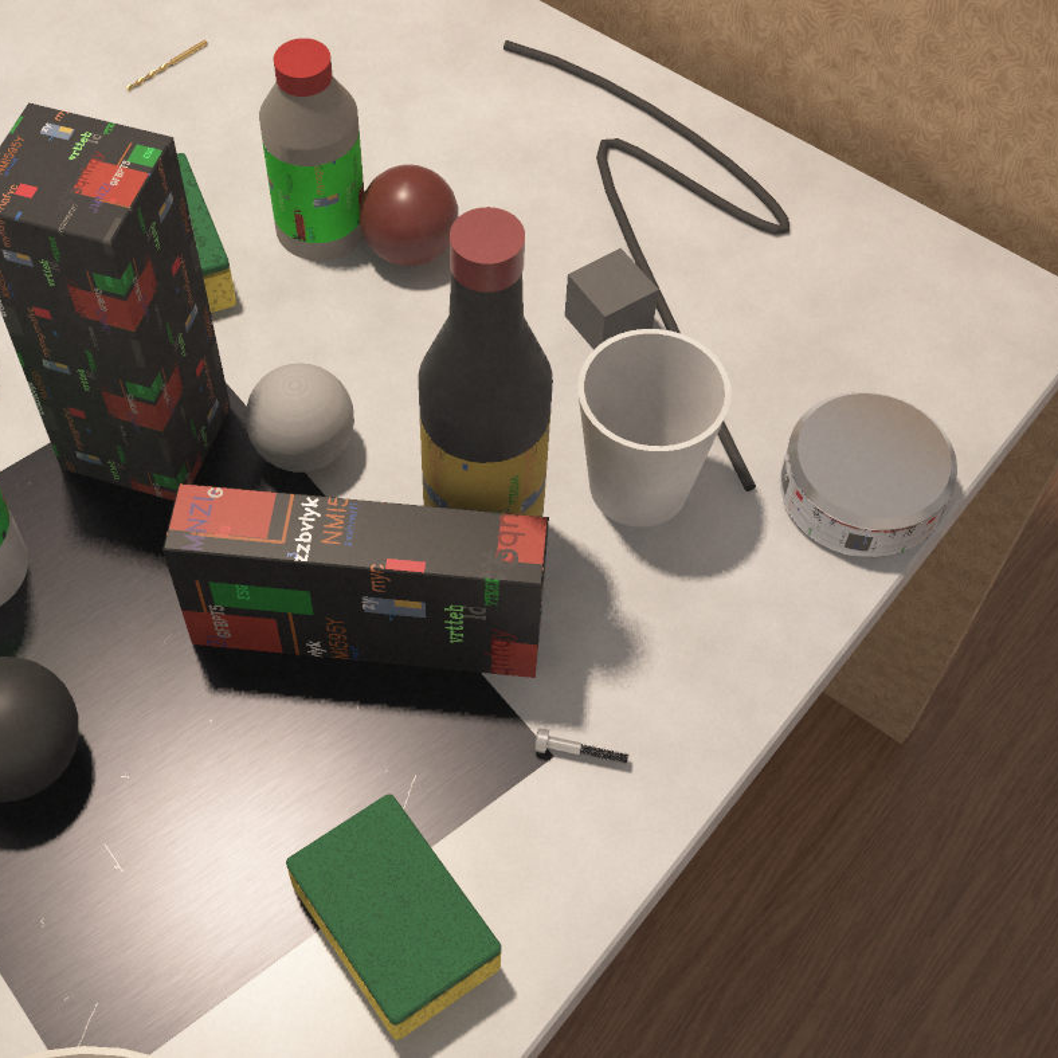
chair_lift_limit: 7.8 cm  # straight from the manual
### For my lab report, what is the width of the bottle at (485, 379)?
about 5.4 cm

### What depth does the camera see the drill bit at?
about 102 cm

